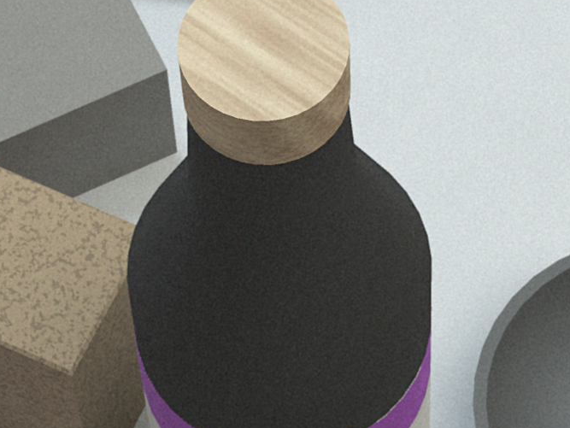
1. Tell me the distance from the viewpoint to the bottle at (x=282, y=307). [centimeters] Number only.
69.8
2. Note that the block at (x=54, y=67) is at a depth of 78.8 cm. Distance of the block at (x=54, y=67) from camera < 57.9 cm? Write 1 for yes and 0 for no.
0
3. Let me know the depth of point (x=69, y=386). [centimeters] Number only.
73.4
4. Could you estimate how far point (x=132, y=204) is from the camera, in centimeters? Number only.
81.7
